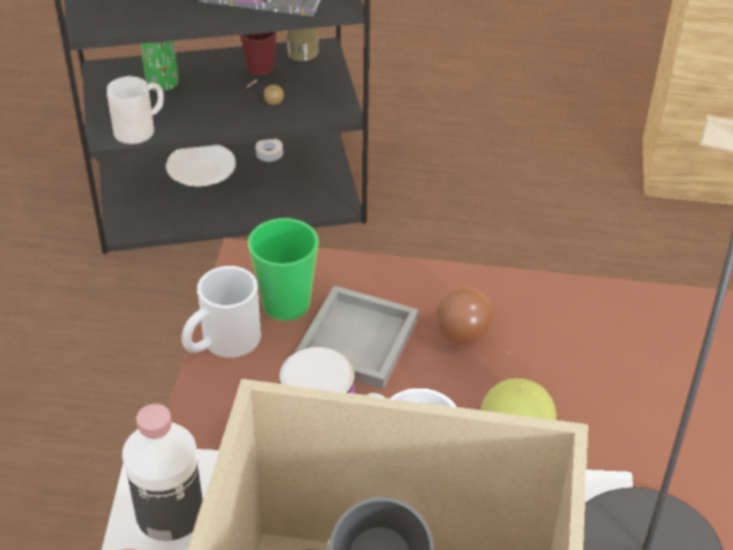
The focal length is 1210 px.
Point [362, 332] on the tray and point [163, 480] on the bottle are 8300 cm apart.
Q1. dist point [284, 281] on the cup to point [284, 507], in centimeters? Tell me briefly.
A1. 29.2 cm or so.

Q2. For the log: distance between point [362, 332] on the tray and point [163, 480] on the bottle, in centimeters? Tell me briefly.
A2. Roughly 36.1 cm. The 8300 cm figure must have the wrong number or unit.

